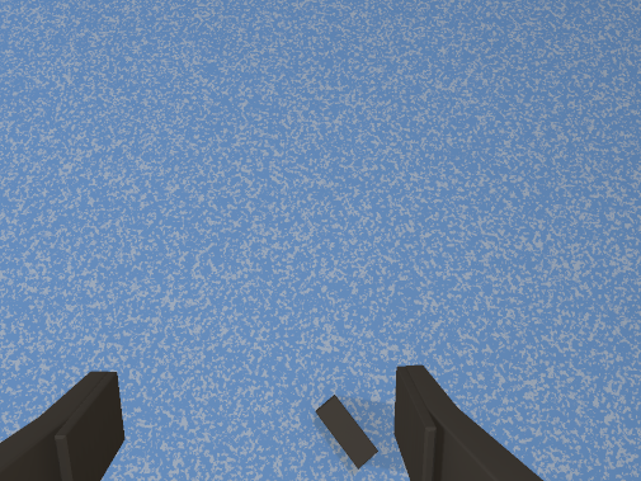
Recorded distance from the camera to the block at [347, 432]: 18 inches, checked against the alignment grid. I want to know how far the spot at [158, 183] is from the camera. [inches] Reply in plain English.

It's 23.5 inches away.

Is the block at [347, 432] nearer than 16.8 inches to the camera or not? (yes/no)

No

